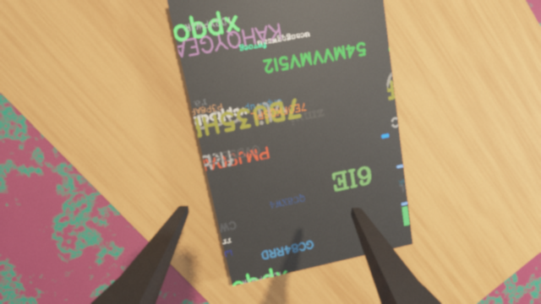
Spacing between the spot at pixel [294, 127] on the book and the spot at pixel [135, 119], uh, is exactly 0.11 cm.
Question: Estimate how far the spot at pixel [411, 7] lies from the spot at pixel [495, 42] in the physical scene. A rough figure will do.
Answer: 0.07 m

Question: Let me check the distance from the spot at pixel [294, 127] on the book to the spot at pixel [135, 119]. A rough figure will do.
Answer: 0.11 cm can't be right. It looks like about 0.11 m.

